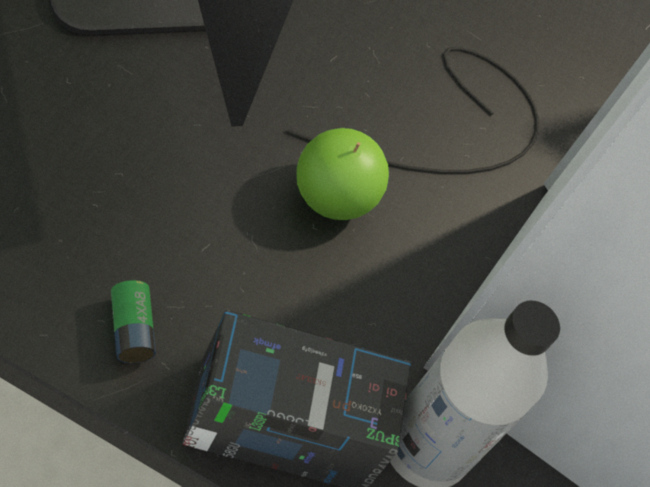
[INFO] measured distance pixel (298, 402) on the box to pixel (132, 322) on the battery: 0.13 m.
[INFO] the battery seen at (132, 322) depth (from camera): 0.97 m.
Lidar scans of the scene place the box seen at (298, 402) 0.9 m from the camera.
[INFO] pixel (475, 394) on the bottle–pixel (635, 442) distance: 0.14 m.
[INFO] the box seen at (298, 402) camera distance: 0.9 m.
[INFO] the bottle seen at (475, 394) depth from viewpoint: 0.87 m.
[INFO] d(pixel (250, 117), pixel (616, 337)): 0.35 m.
